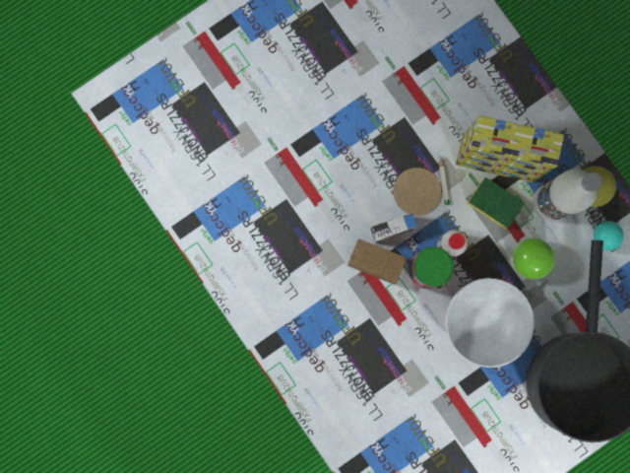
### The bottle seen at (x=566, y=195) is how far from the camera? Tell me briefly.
Approximately 6.2 feet.

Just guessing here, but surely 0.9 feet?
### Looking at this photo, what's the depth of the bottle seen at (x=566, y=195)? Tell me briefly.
About 6.2 feet.

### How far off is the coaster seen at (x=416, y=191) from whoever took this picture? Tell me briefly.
It's 6.8 feet away.

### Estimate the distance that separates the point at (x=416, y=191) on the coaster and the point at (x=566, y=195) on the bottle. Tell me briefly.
It comes to 1.1 feet.

